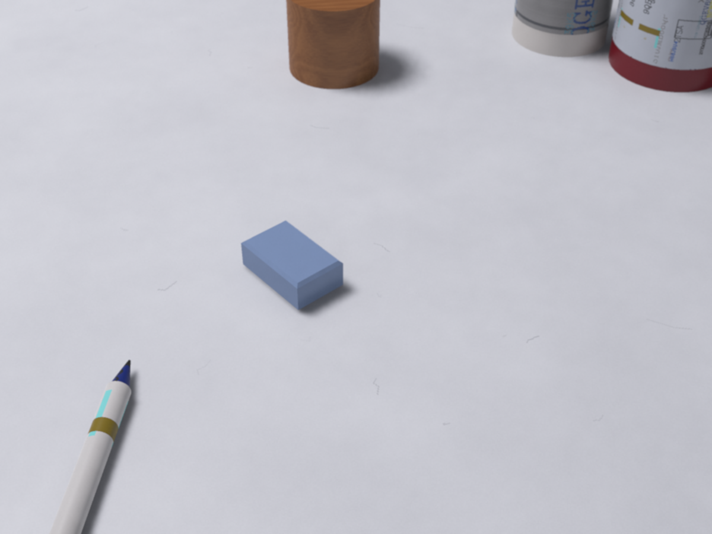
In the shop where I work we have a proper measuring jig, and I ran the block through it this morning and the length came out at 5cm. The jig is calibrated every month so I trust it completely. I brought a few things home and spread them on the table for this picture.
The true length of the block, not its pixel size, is 5cm.
